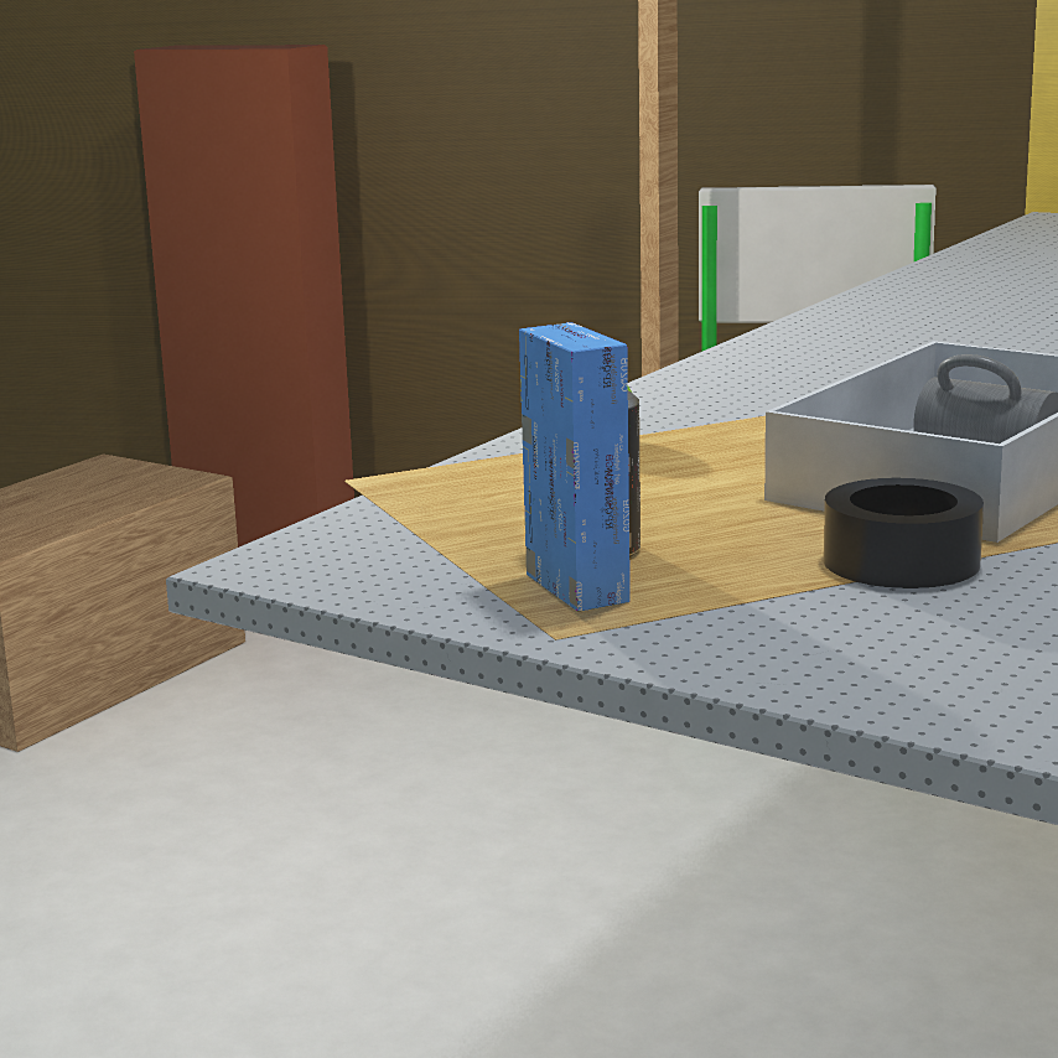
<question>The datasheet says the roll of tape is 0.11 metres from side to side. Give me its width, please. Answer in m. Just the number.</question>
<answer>0.11</answer>
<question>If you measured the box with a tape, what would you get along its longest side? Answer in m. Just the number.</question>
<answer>0.2</answer>
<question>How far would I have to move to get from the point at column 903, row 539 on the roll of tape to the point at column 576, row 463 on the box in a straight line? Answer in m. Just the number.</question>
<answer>0.24</answer>
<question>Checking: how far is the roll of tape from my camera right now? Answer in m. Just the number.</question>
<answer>1.3</answer>
